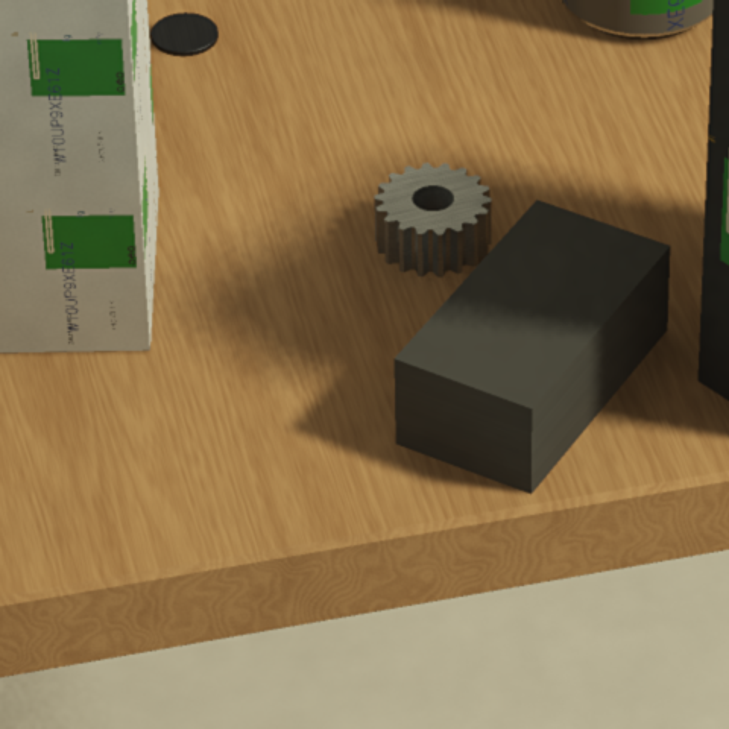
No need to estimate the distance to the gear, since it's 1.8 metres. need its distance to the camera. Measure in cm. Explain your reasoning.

Depth ≈ 180.0 cm (from the question)
So the depth is 180.0 cm.
